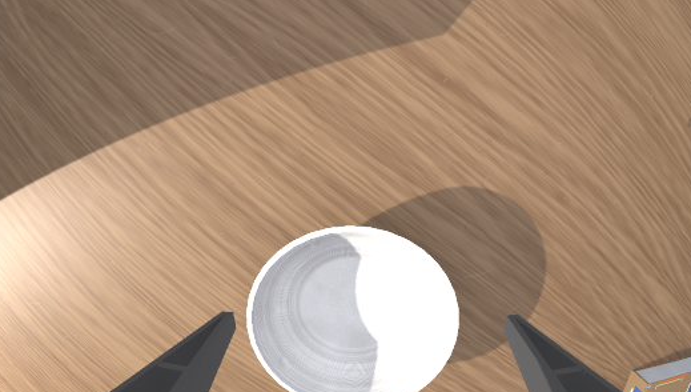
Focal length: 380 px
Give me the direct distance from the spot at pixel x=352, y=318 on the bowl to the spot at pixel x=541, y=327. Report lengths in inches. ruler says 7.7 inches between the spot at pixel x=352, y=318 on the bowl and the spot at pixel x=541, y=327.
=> 7.7 inches.
